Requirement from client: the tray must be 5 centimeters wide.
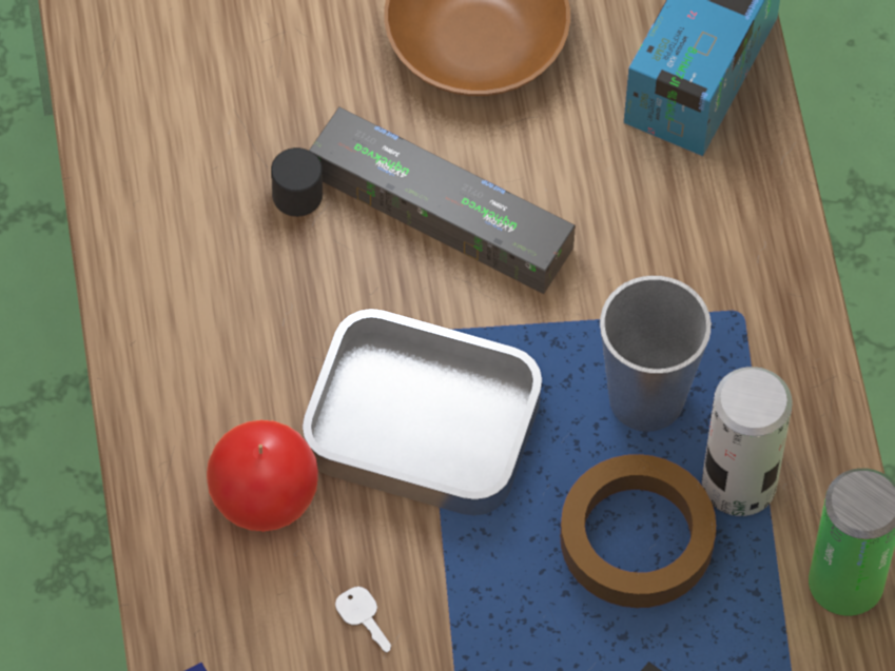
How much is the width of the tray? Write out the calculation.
Depth: about 293.5 cm
Edge pixels: (317, 382), (526, 442)
Apparent size = sqrt((526 - 317)^2 + (442 - 382)^2) = 217 px
Focal length: about 4140 px
Actual size = depth * apparent size / focal length = 293.5 * 217 / 4140 = 15.4 cm
